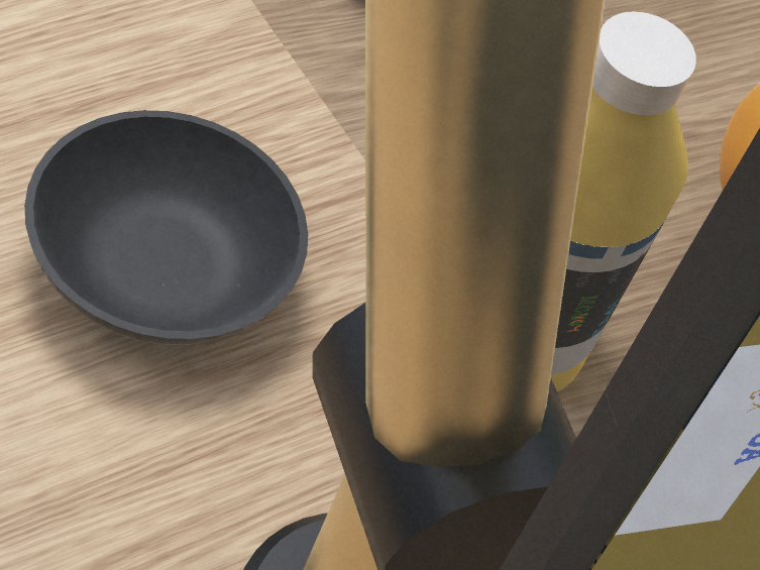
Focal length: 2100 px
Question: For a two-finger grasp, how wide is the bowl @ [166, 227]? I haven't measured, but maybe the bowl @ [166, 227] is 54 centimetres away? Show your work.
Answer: Depth ≈ 70.7 cm
Edges: (26, 227), (306, 227)
Span in pixels = 306 − 26 = 280 px
Real span = depth × span in pixels / focal length = 70.7 × 280 / 2100 = 9.4 cm
